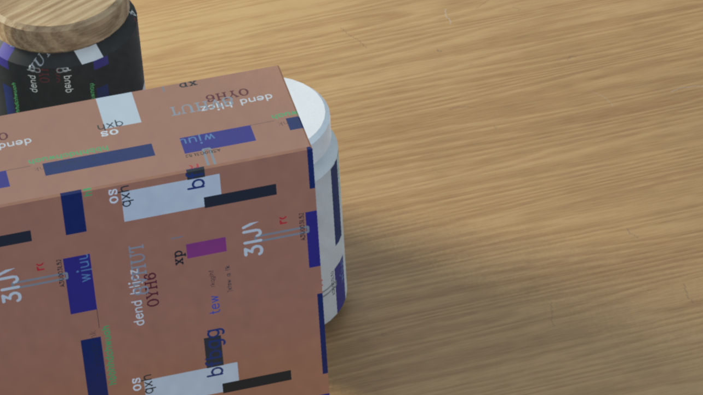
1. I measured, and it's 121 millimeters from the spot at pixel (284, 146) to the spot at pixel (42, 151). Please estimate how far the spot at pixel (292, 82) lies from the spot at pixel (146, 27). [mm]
319 millimeters
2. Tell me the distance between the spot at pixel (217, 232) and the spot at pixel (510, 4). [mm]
554 millimeters
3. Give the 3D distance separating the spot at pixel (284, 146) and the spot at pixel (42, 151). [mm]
121 millimeters
